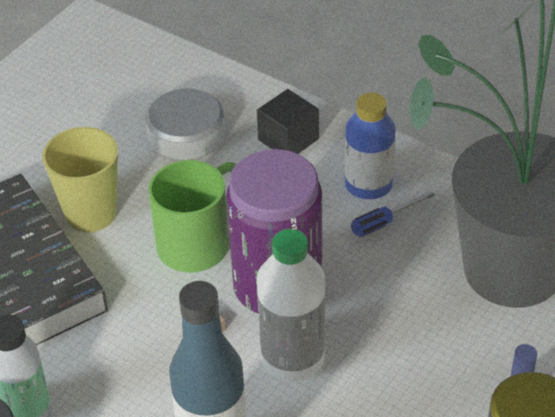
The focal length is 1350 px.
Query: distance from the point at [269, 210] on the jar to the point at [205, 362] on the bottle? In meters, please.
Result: Roughly 0.19 m.
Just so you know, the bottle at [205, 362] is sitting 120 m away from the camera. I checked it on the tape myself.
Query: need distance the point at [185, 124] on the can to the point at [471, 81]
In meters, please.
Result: Roughly 1.184 m.
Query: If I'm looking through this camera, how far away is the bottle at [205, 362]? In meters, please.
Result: I think there's been a mix-up: it looks like 1.062 m, not 120 m.
